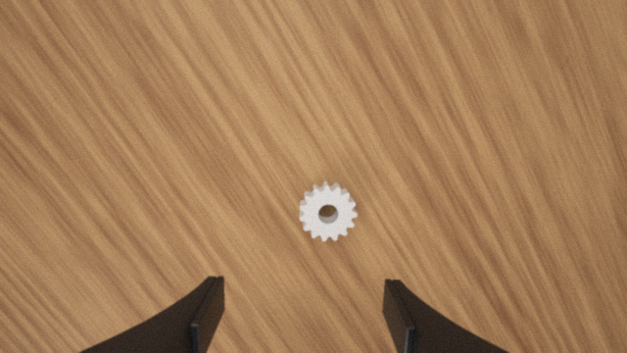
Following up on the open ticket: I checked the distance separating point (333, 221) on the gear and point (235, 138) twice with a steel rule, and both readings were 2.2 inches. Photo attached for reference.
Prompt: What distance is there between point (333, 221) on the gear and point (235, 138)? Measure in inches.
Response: 2.2 inches.

